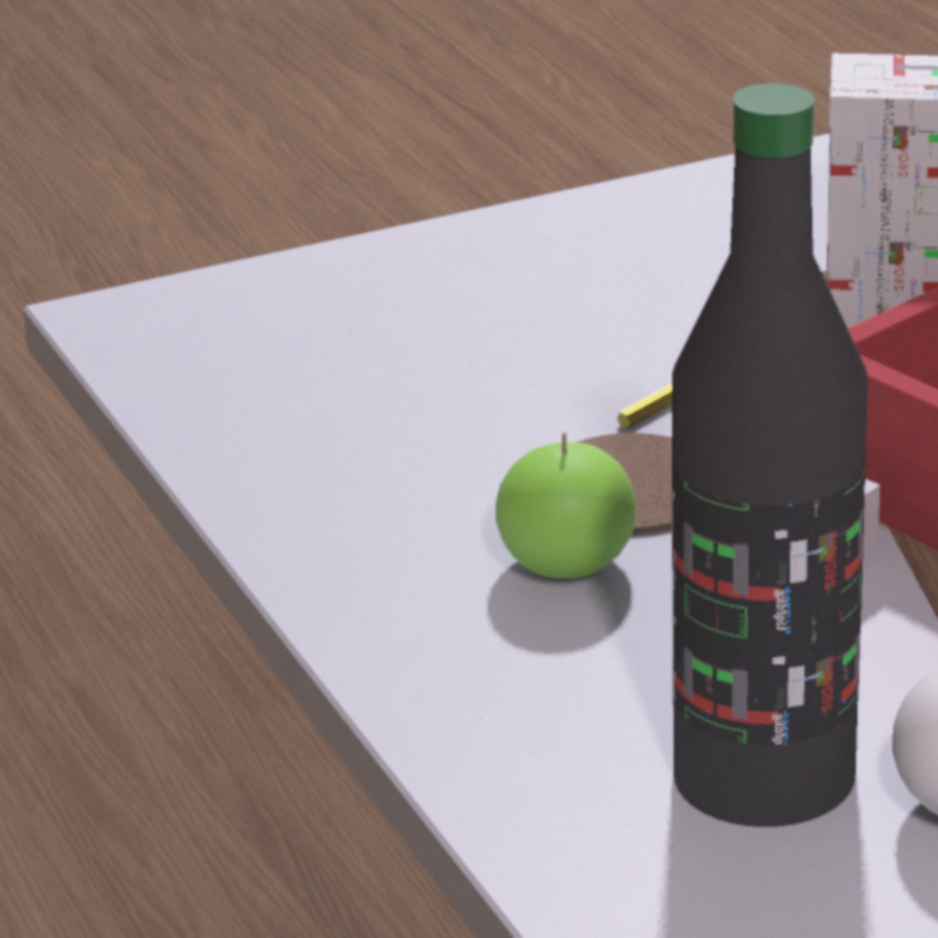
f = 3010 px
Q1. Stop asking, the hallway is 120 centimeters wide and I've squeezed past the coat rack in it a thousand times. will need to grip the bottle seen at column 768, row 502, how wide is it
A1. Somewhere near 7.4 centimeters.

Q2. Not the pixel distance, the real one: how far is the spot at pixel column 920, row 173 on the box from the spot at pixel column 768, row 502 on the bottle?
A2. Roughly 40.4 centimeters in a straight line.

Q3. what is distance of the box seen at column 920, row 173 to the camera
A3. It's about 151.3 centimeters away.

